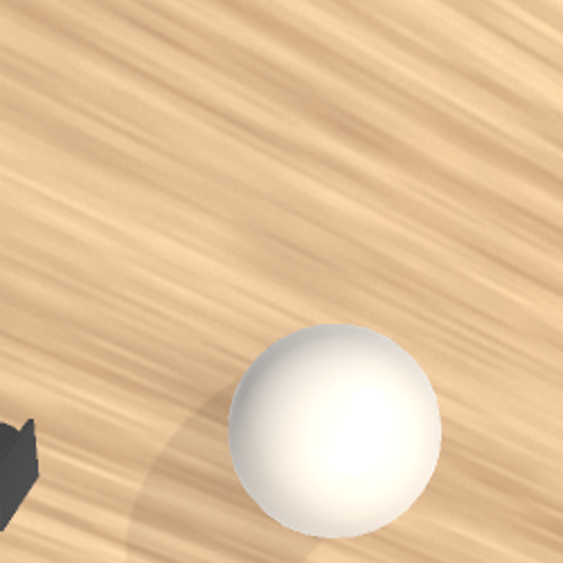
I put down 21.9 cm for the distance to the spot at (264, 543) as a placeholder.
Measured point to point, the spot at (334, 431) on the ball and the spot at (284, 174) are 6 cm apart.
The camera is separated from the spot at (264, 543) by 18.9 cm.
